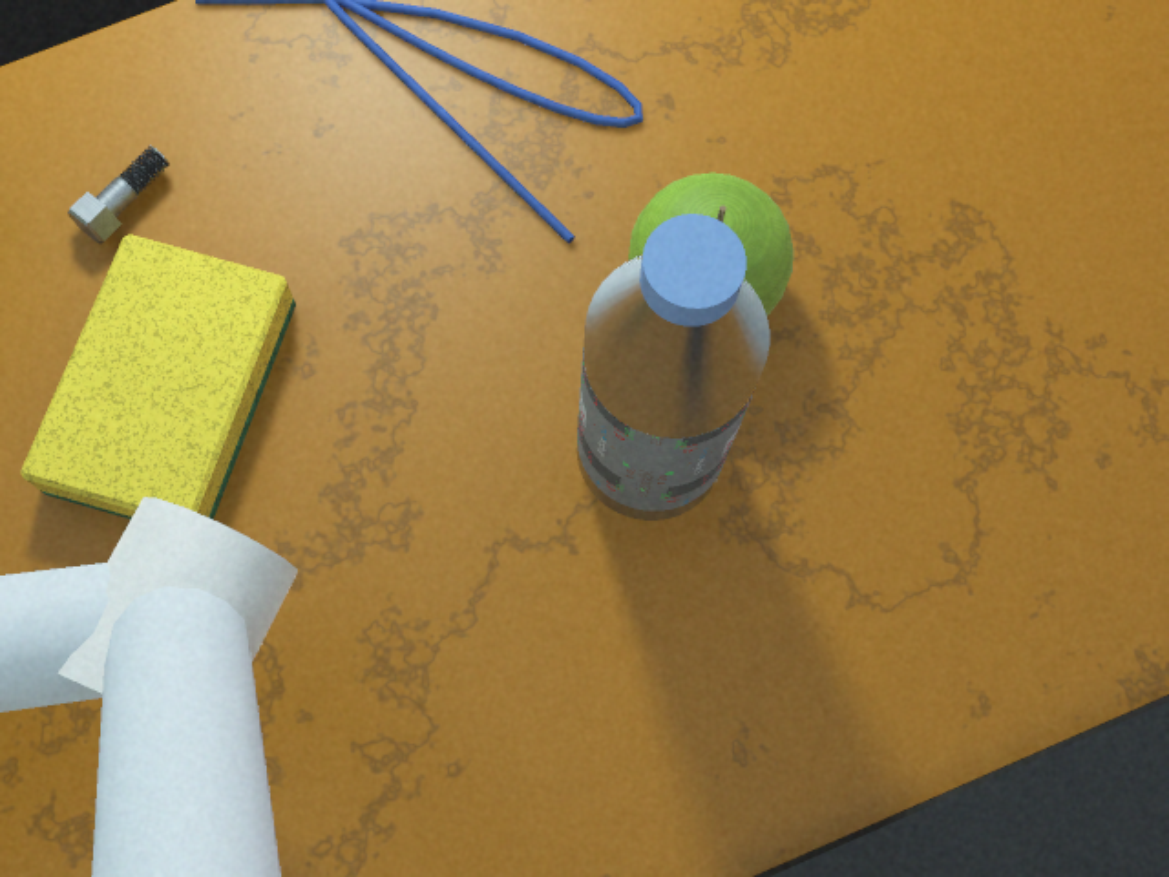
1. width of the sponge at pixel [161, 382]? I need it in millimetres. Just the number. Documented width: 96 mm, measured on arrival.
96
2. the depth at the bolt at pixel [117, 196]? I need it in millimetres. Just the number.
739
